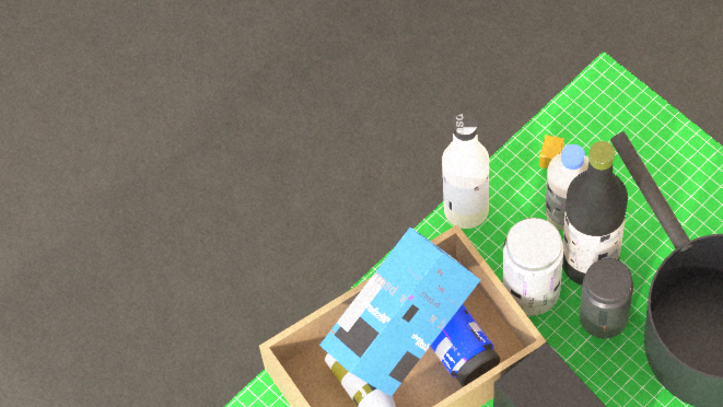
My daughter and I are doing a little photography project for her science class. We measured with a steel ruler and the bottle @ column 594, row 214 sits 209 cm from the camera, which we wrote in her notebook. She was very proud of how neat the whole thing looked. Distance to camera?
209 cm.
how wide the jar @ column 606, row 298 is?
Approximately 5 cm.
